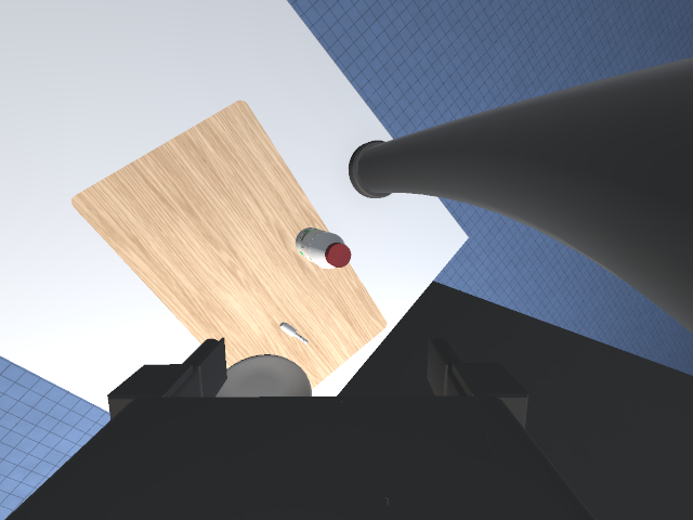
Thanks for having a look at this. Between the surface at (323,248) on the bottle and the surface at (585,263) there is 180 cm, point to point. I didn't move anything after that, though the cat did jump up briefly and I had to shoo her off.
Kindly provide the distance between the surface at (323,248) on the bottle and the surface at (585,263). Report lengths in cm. 180
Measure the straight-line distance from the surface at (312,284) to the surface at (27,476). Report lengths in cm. 112.9
